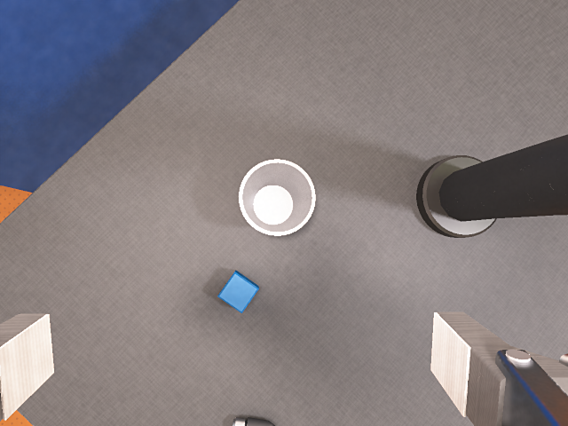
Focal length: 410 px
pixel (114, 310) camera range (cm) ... 43
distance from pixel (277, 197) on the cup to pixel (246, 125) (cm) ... 9
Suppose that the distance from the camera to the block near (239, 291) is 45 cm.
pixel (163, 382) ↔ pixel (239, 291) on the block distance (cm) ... 14
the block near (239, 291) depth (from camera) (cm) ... 45
